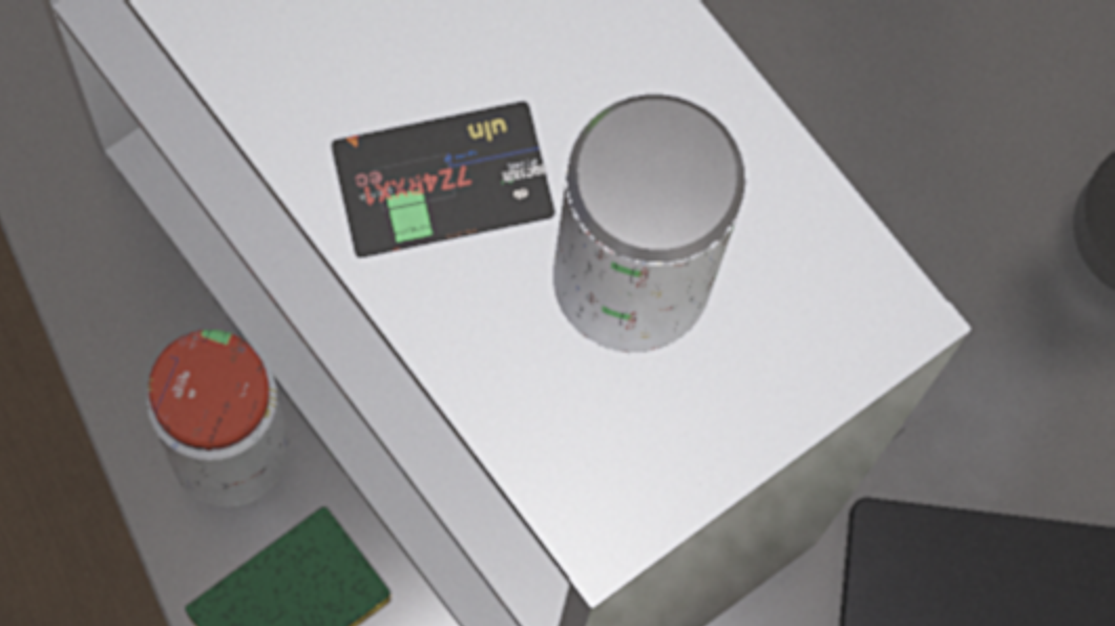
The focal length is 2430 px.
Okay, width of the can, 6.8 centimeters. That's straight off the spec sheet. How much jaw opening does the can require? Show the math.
Real span = 6.8 cm (your figure)
So the width is 6.8 cm.
